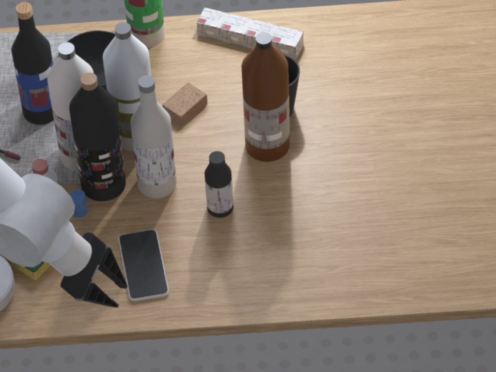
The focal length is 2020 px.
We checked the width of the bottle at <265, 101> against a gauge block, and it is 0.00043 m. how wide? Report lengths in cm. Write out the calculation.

0.00043 m can't be right, so I'll go by the picture.
Distance from the camera ≈ 381.4 cm
Edge pixels: (242, 97), (288, 96)
Apparent span = √((288 − 242)² + (97 − 96)²) = 46 px
True span = distance from the camera × apparent span / focal length = 381.4 × 46 / 2020 = 8.7 cm
